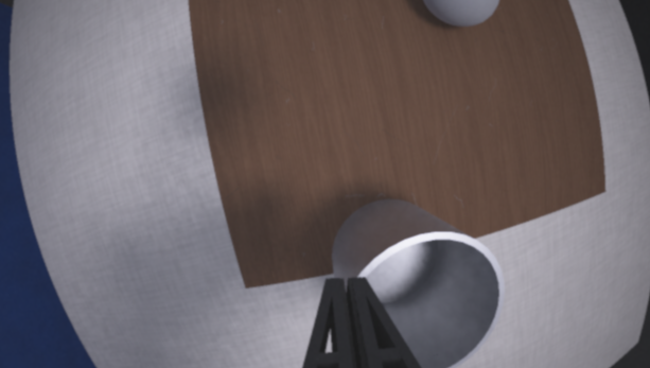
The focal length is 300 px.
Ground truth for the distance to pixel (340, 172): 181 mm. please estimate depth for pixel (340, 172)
181 mm.
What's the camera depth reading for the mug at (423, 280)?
186 mm.
